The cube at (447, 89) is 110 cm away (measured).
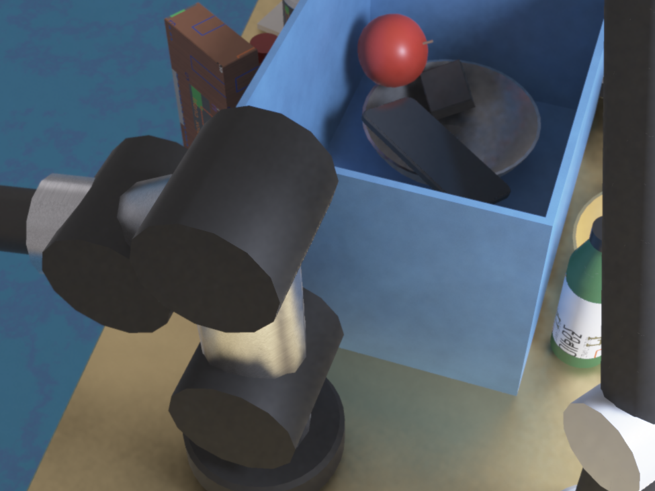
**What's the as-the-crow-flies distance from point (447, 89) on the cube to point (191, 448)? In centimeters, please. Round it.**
45 cm.

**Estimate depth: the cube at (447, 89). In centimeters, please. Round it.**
110 cm.

